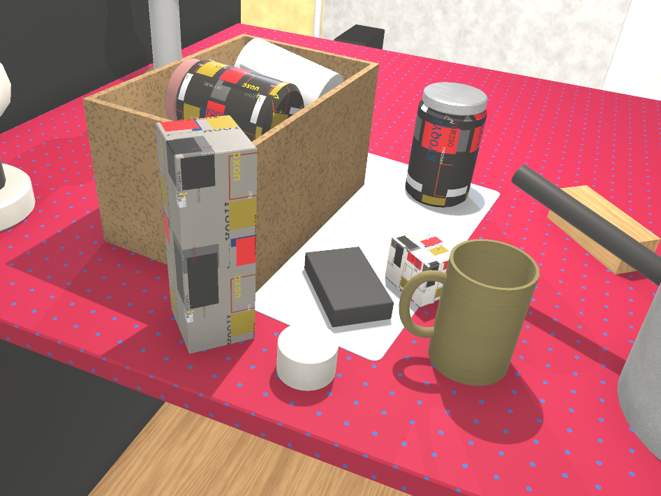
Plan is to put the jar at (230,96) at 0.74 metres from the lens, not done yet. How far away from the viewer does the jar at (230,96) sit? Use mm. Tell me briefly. Roughly 661 mm.
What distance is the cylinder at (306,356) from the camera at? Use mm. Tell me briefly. The cylinder at (306,356) sits about 548 mm away.
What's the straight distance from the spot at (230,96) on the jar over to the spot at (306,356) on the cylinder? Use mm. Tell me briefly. approx 288 mm
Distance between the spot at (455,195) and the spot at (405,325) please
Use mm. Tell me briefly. They're about 306 mm apart.
